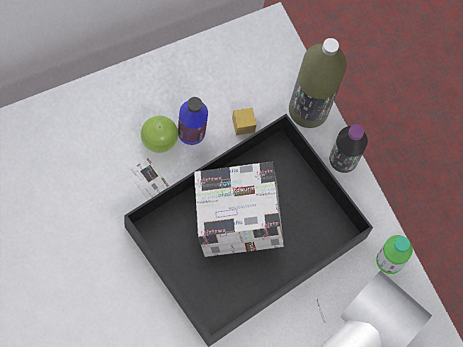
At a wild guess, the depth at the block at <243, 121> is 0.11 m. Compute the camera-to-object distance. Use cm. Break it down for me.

True size: about 4.8 cm
Opposite edges: (233, 123), (255, 119)
Apparent size = sqrt((255 - 233)^2 + (123 - 119)^2) = 22 px
Focal length: about 1160 px
Depth = focal length * true size / apparent size = 1160 * 4.8 / 22 = 253.1 cm
